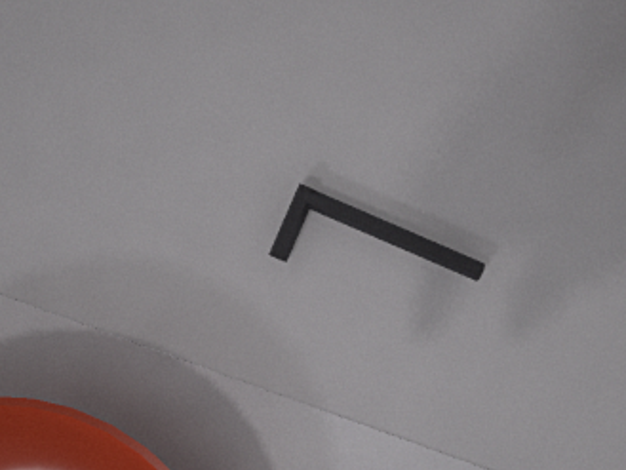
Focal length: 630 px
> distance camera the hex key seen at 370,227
It's roughly 24 cm from the lens.
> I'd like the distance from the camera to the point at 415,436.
24.2 cm or so.
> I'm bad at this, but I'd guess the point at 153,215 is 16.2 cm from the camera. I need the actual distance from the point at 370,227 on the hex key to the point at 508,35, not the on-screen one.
9.5 cm
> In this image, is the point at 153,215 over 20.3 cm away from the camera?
yes
